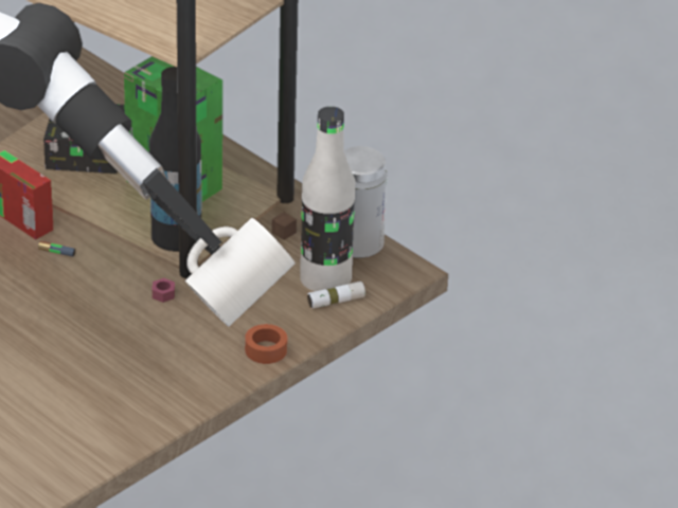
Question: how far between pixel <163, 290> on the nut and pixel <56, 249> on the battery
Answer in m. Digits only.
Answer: 0.15

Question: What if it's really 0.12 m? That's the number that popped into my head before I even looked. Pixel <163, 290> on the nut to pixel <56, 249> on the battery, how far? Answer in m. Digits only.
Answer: 0.15

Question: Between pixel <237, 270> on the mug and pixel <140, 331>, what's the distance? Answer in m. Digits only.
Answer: 0.29

